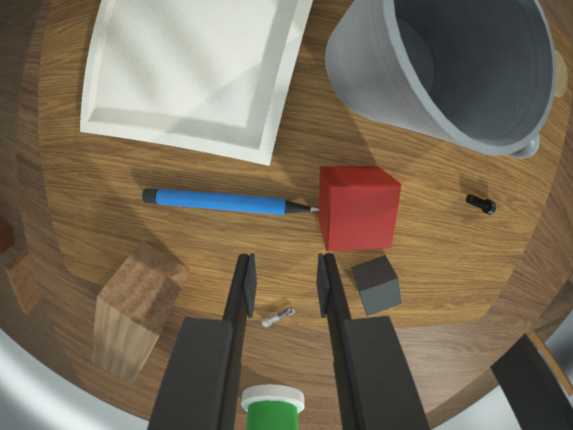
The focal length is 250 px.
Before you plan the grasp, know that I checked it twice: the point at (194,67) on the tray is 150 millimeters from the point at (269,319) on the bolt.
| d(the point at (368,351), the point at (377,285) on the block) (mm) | 79 |
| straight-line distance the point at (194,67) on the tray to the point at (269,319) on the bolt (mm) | 150 |
